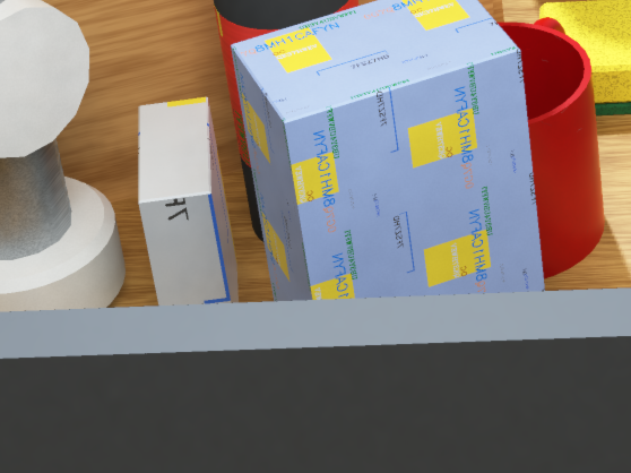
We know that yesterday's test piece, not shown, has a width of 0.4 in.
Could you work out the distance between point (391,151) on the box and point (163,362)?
~13 in
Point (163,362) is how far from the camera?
~29.8 in
